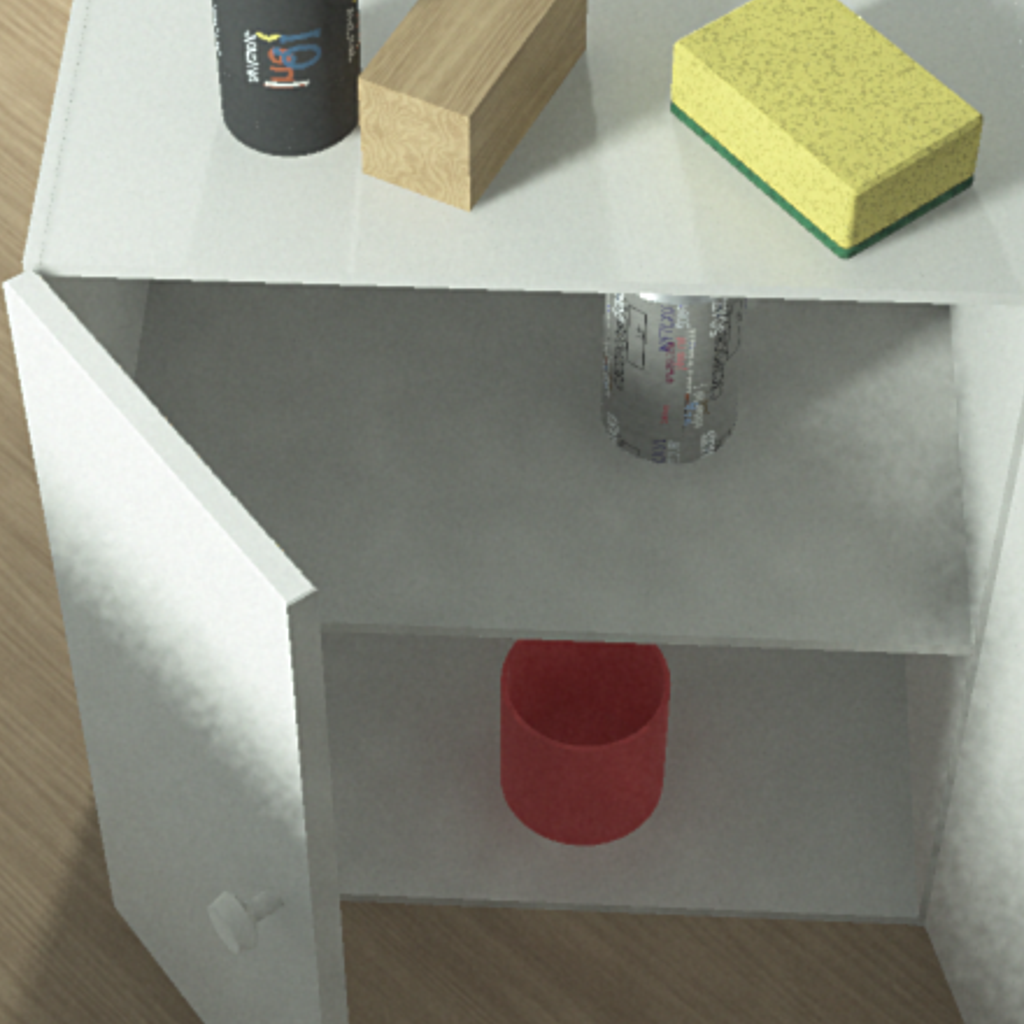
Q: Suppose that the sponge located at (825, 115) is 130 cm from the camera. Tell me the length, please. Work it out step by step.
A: Distance from the camera ≈ 130.0 cm (as stated)
Edges: (716, 20), (934, 206)
Size in pixels = √((934 − 716)² + (206 − 20)²) = 287 px
Focal length ≈ 3110 px
True size = distance from the camera × size in pixels ÷ focal length = 130.0 × 287 ÷ 3110 = 12.0 cm
